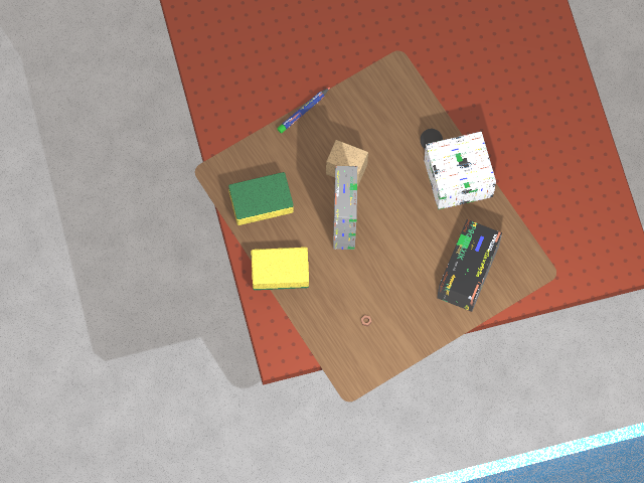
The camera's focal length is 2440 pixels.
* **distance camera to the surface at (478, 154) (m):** 4.2
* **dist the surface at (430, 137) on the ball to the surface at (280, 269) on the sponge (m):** 0.36
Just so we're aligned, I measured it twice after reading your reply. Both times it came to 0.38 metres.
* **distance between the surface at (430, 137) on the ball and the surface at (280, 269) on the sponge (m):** 0.38
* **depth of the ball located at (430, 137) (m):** 4.55
